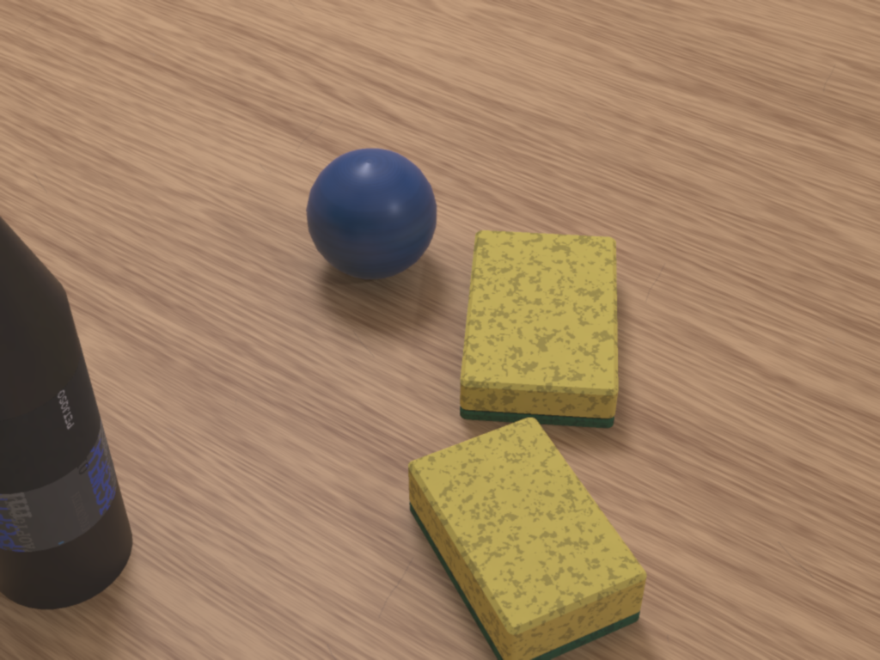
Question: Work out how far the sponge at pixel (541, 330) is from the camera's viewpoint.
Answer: About 621 mm.

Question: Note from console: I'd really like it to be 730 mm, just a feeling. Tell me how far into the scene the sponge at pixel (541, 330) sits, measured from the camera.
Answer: About 621 mm from the camera.

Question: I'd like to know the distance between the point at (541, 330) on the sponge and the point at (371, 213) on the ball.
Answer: My estimate is 101 mm.

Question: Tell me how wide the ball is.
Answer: It's about 65 mm across.

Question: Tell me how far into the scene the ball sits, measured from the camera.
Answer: Close to 638 mm.

